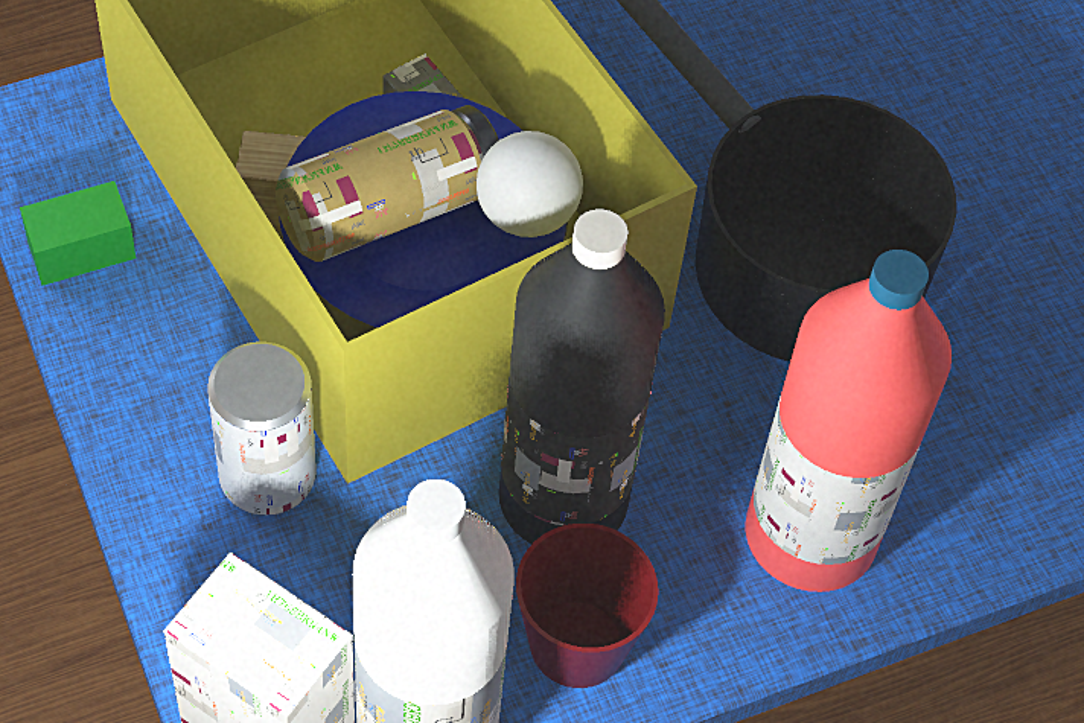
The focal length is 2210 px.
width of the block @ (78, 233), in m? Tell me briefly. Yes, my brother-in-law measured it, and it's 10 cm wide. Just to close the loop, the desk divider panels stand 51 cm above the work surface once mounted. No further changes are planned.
According to the information above, 0.1 m.
